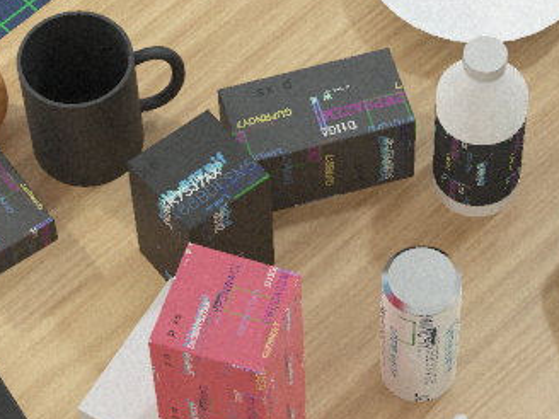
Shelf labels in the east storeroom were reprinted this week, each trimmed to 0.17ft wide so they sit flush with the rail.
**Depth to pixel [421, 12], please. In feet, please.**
6.5ft

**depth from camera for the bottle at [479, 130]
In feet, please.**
5.9ft

